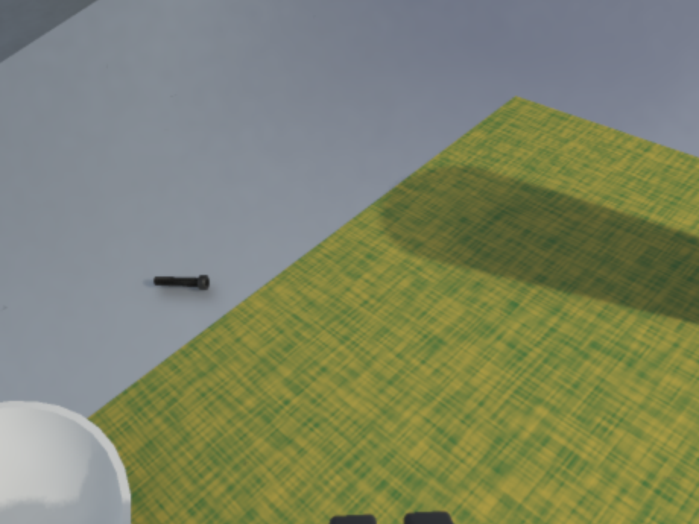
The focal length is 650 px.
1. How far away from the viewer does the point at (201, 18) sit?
~575 mm
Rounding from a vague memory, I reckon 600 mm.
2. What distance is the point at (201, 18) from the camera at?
~575 mm
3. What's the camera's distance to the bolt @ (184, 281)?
~329 mm
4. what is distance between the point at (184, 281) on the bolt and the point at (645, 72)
~314 mm
